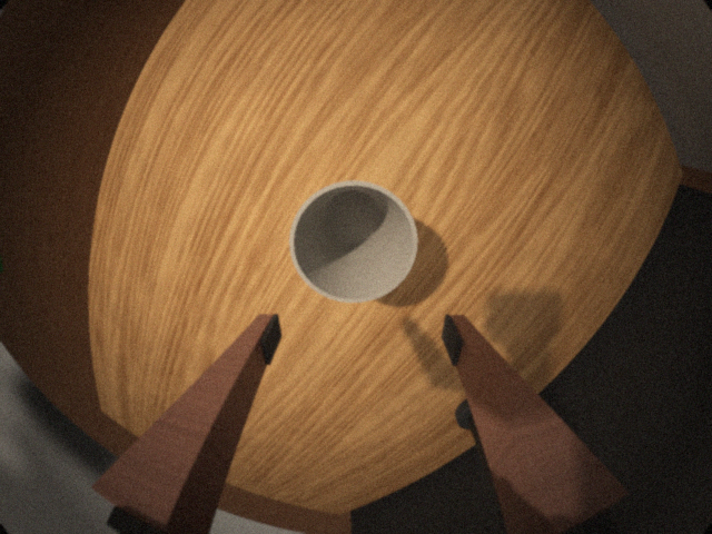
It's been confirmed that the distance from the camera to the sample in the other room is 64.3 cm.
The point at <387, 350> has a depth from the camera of 33.2 cm.
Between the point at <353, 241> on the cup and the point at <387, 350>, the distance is 15 cm.
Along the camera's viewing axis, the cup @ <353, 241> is 27.2 cm out.
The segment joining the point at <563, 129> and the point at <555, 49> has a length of 10.5 cm.
